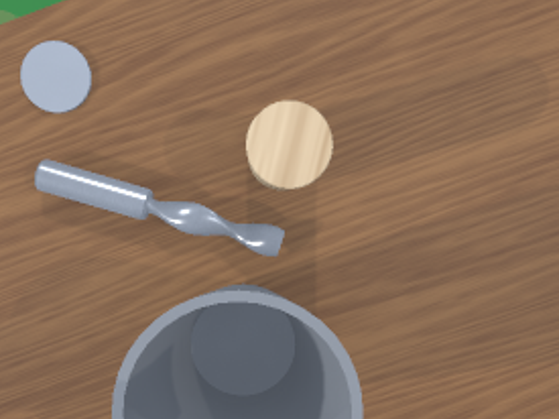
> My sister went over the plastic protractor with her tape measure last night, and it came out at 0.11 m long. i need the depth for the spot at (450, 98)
0.245 m.
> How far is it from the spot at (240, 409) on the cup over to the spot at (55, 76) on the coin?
0.141 m.
